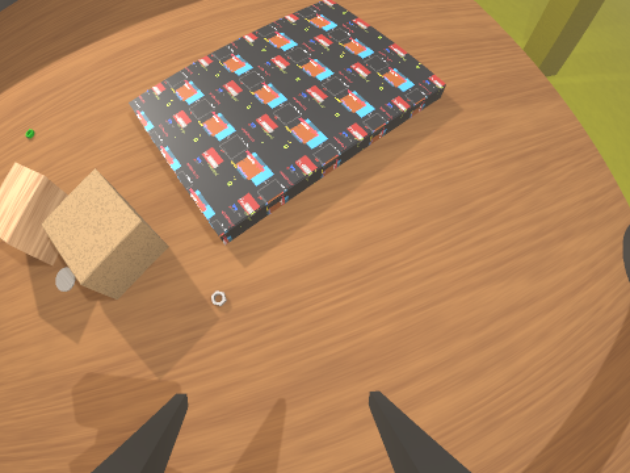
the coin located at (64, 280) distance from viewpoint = 0.25 m.
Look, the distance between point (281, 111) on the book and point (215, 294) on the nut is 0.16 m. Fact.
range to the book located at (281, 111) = 0.29 m.
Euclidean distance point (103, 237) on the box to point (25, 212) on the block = 0.08 m.
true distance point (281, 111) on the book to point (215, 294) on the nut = 0.16 m.
